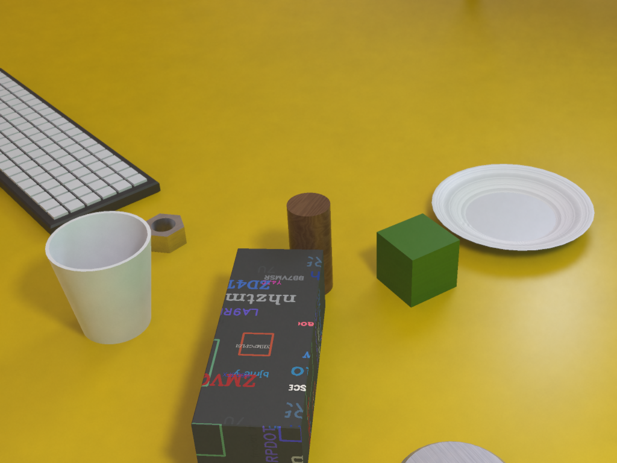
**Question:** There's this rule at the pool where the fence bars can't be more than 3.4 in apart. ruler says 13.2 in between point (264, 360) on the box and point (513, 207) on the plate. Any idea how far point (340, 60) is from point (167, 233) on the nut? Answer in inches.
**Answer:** I get 17.1 in.

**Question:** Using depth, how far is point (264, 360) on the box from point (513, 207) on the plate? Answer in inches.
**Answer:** I get 13.2 in.

